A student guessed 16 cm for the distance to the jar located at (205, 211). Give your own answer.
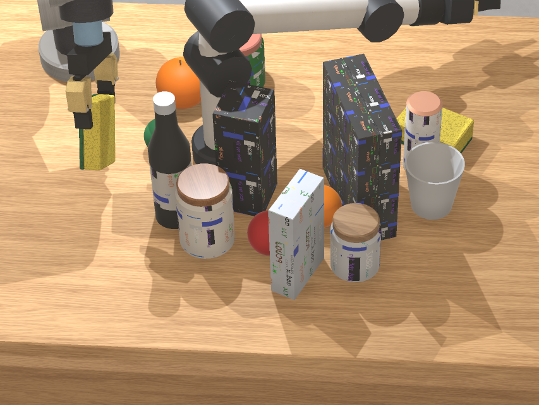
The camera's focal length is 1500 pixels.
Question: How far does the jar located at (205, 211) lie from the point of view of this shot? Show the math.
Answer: Real span ≈ 13.9 cm
Opposite edges: (201, 163), (207, 258)
Span in pixels = √((207 - 201)² + (258 - 163)²) = 95 px
Depth = focal length × real span / span in pixels = 1500 × 13.9 / 95 = 219.5 cm
